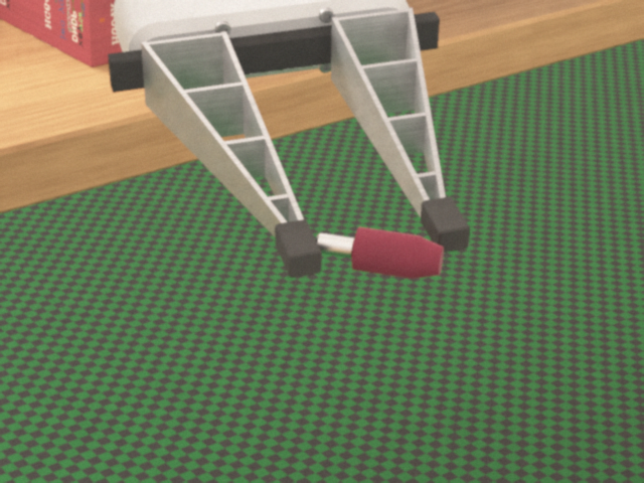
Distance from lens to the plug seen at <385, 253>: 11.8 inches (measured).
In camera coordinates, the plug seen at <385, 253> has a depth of 11.8 inches.
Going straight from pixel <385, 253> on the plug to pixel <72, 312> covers 54 inches.
